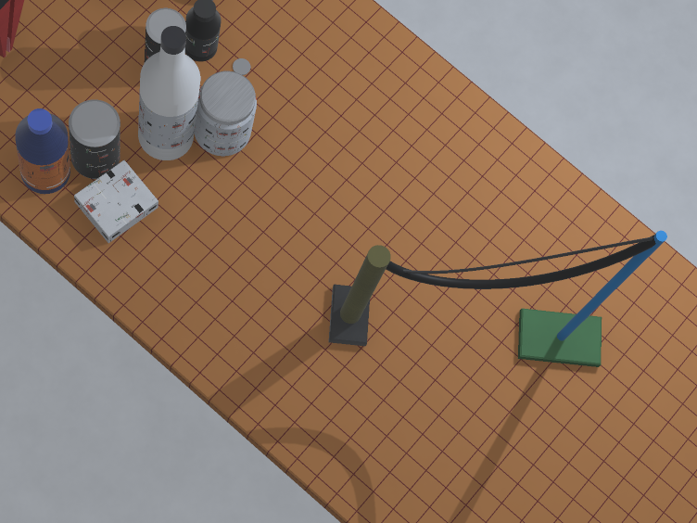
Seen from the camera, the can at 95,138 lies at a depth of 2.02 m.
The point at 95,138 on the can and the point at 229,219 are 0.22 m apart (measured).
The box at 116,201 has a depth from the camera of 2.03 m.
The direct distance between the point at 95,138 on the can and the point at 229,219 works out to 0.22 m.
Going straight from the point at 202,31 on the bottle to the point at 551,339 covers 0.61 m.
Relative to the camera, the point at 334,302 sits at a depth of 2.04 m.
